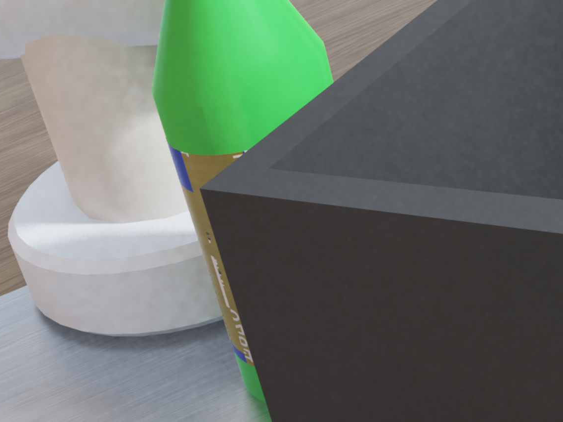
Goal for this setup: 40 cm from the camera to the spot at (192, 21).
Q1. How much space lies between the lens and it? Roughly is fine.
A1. About 35 cm

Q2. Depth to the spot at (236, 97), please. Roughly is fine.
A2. About 35 cm

